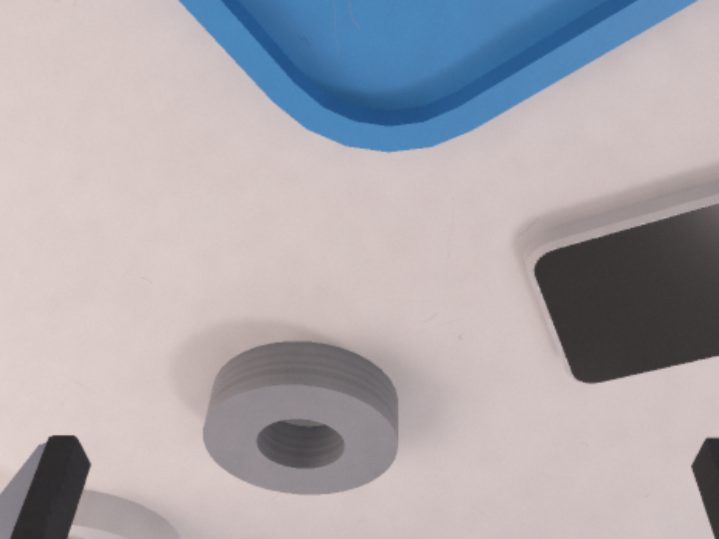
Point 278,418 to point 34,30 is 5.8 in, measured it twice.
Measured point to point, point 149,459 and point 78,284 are 4.2 in apart.
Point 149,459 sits 12.8 in from the camera.
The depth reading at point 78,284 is 9.9 in.
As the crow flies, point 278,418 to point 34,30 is 5.8 in.
